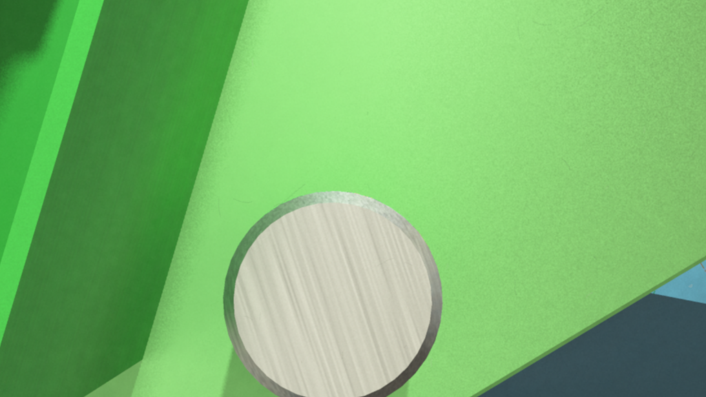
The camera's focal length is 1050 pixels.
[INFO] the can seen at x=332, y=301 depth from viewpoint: 35.1 cm
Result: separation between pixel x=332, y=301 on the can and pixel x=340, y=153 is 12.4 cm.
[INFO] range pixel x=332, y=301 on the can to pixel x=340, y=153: 12.4 cm
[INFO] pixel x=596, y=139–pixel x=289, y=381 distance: 19.2 cm
